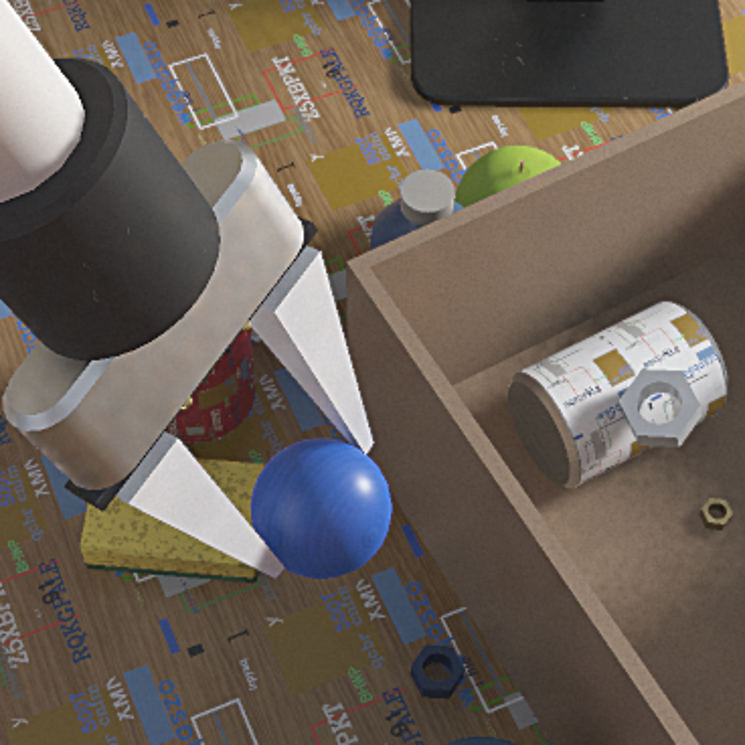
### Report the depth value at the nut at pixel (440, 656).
940 mm

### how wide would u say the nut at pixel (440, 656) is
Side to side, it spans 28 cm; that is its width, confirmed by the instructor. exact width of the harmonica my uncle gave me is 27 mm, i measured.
About 28 mm, going by the photo. Is 28 cm a typo?

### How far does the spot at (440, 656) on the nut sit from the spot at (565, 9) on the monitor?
498 mm

